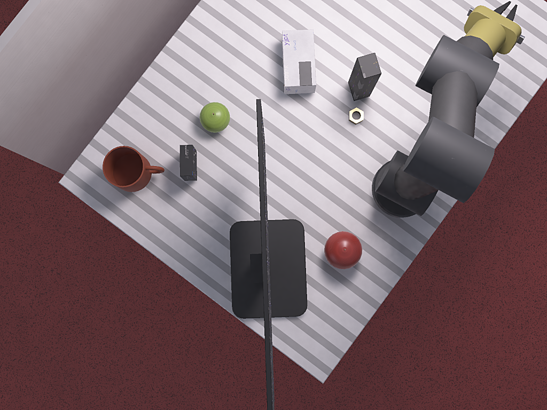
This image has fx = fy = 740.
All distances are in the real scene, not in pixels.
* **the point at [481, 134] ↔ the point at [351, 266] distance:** 0.44 metres.
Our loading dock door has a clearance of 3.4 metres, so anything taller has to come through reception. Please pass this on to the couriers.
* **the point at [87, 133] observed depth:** 2.13 metres.
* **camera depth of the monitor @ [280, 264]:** 1.68 metres.
